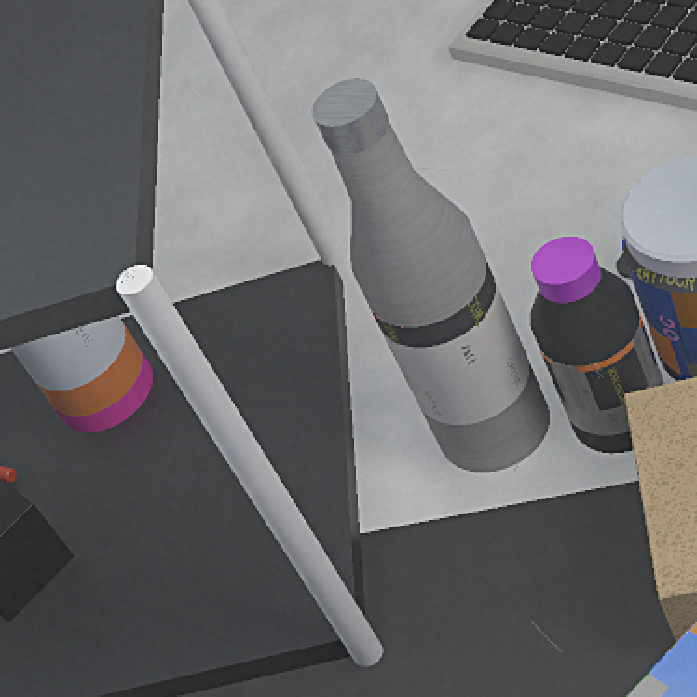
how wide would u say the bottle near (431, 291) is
Approximately 5.8cm.

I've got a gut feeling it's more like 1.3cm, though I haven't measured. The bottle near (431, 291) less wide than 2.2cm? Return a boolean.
False

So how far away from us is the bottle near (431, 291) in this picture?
The bottle near (431, 291) sits about 80.6cm away.

